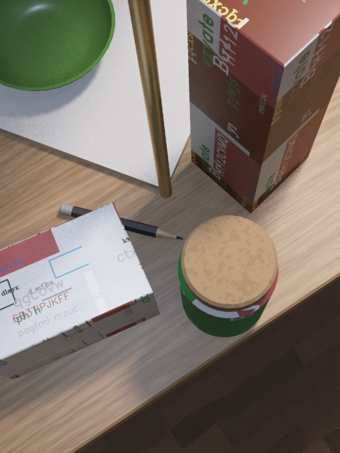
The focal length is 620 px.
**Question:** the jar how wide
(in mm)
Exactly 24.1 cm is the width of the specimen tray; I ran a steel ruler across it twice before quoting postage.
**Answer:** 62

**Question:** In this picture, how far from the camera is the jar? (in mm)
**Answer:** 368

